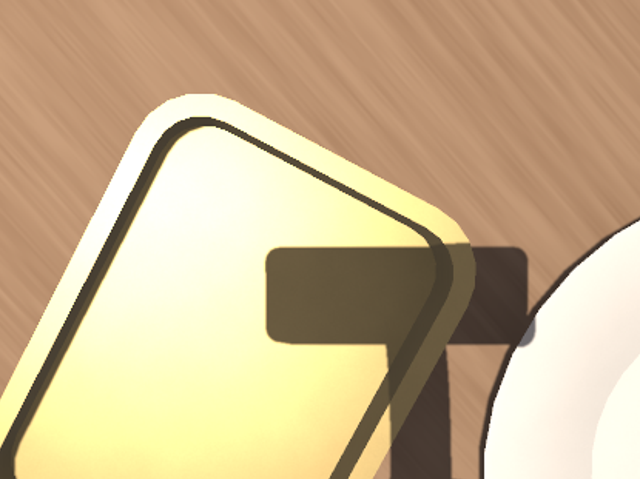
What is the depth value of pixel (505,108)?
25.7 centimetres from the camera.
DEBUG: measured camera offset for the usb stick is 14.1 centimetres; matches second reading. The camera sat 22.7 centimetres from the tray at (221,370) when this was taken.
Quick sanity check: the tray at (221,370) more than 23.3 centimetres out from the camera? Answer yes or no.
no
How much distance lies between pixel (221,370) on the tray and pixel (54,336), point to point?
It comes to 5.4 centimetres.
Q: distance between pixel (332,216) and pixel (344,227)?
Straight line: 0.5 centimetres.
